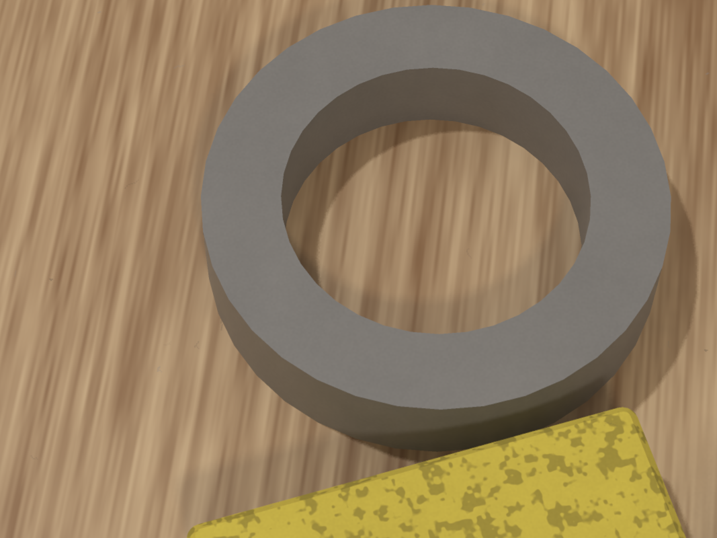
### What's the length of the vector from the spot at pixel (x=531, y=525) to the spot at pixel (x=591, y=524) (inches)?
0.5 inches

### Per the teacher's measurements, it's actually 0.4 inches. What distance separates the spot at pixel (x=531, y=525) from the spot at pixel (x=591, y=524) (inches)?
0.4 inches

